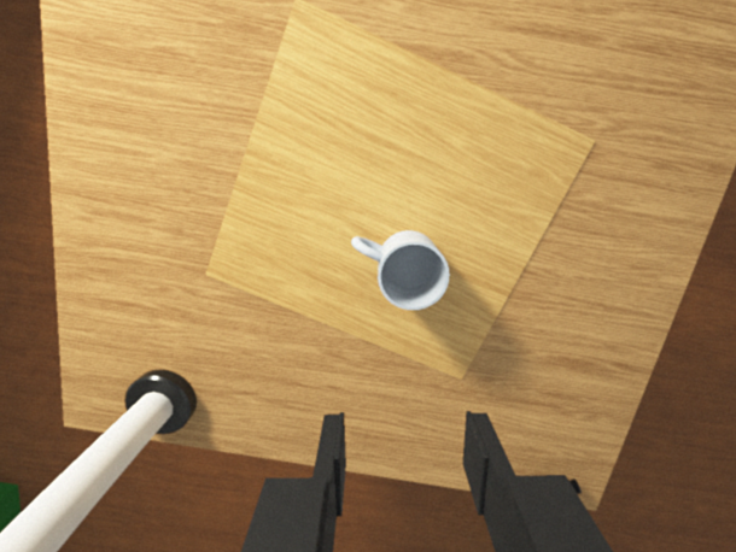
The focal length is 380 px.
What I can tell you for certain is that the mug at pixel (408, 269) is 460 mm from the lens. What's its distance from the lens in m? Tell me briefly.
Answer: I'll go with the given 0.46 metres.
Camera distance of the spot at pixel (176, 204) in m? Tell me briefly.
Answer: 0.455 metres.
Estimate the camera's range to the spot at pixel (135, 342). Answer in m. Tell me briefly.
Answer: The depth is 0.505 metres.
